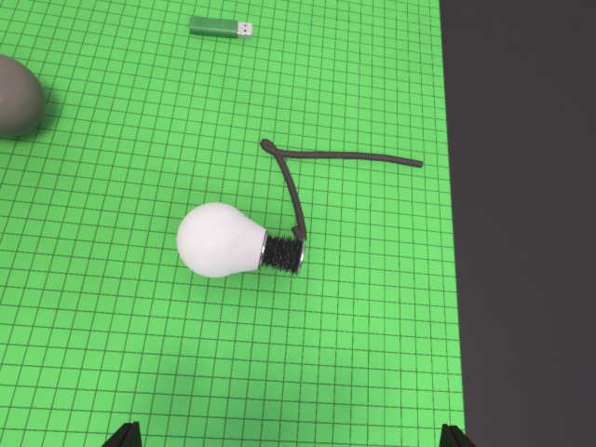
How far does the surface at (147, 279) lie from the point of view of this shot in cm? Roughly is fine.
23 centimetres
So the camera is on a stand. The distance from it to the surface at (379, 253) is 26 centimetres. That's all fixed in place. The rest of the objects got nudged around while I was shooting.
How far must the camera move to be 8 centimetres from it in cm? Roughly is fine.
18 centimetres
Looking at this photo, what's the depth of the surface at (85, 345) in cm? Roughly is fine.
22 centimetres
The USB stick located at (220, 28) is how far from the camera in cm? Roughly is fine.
29 centimetres
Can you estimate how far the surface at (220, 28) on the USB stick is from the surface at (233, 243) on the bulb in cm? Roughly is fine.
19 centimetres
